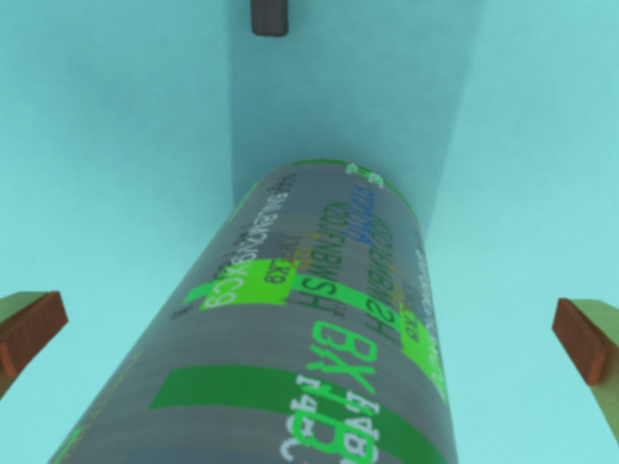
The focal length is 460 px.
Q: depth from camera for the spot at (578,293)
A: 0.153 m.
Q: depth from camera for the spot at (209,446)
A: 0.051 m.
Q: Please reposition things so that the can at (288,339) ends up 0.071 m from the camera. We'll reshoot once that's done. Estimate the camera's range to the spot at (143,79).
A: 0.144 m.
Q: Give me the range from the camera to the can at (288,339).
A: 0.066 m.
